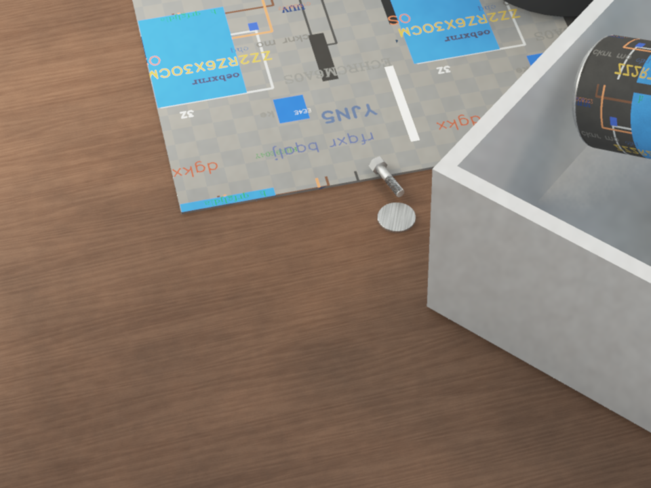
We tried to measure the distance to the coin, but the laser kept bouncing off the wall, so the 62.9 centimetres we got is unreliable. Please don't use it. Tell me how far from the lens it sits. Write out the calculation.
Physical size ≈ 2.3 cm
Opposite edges: (378, 217), (415, 217)
Size in the image = 415 − 378 = 37 px
Focal length ≈ 1730 px
Distance from the camera = focal length × physical size / size in the image = 1730 × 2.3 / 37 = 107.5 cm
